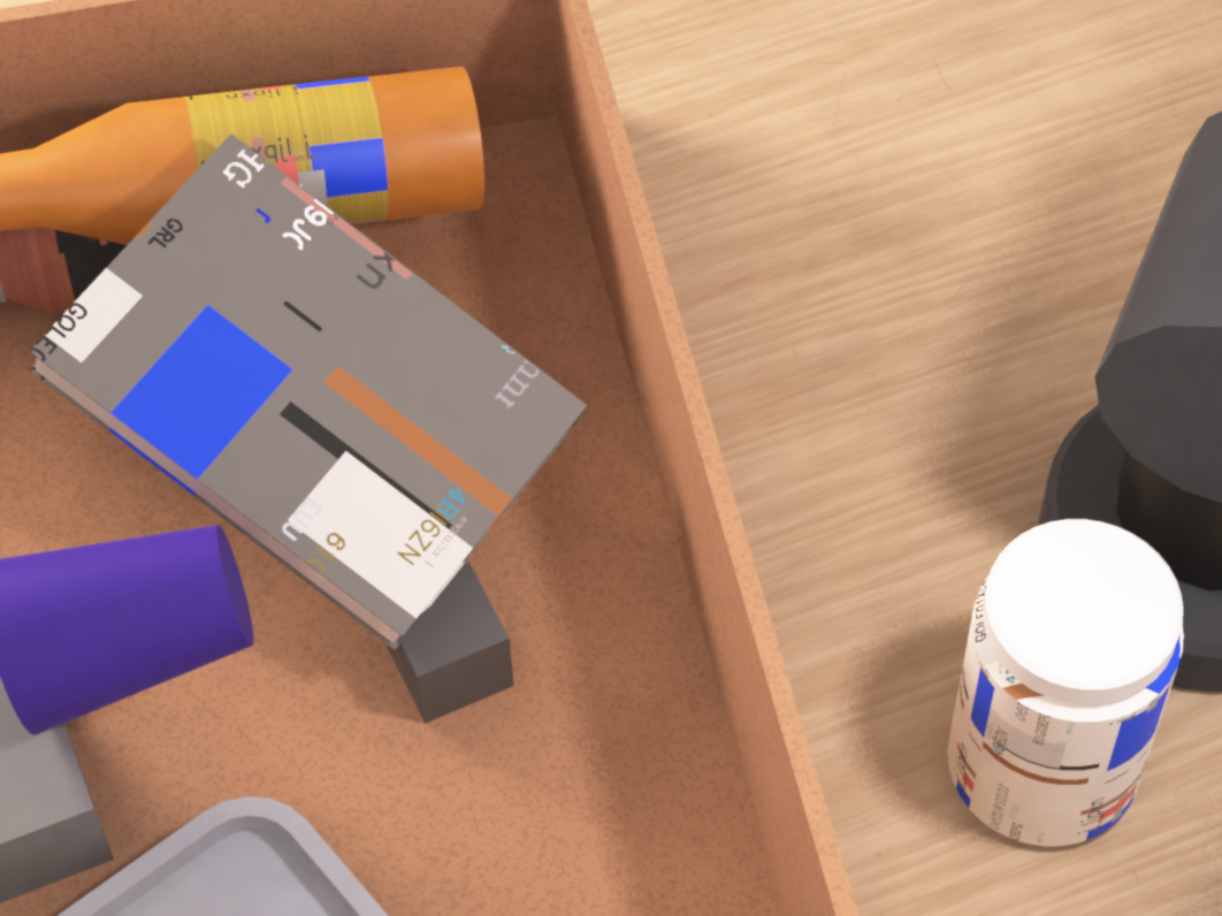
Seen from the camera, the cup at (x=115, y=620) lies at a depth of 963 mm.
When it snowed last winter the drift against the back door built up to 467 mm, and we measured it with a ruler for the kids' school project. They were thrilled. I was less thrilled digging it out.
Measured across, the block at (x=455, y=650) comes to 43 mm.
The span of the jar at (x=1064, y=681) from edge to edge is 73 mm.
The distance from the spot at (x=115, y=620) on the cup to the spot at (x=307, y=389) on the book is 127 mm.
